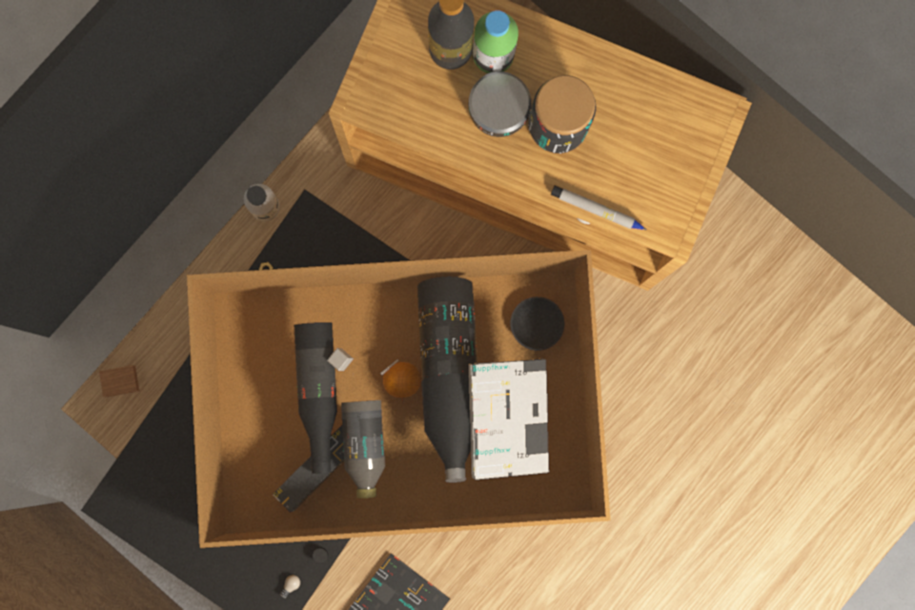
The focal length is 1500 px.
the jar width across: 0.08 m
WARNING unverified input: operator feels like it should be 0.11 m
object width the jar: 0.08 m
